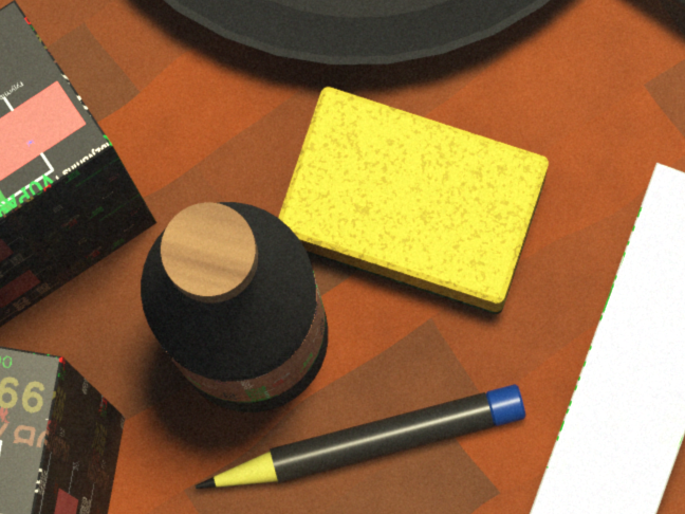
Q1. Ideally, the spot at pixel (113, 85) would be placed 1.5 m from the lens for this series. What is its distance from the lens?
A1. 1.3 m.

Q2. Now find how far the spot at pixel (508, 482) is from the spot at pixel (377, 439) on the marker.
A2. 0.05 m.

